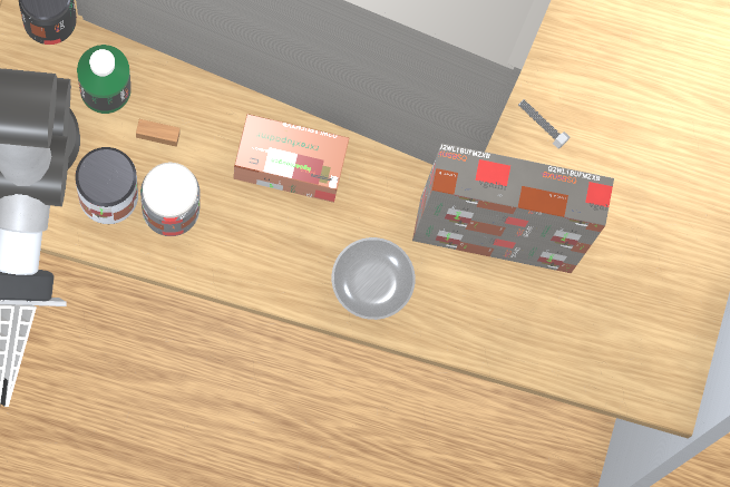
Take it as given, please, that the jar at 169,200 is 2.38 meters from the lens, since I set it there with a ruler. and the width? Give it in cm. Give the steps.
Depth = 238.0 cm (as stated)
Endpoints: (142, 199), (198, 199)
Size in the image = 198 - 142 = 56 px
Focal length ≈ 2760 px
True size = depth · size in the image / focal length = 238.0 · 56 / 2760 = 4.8 cm
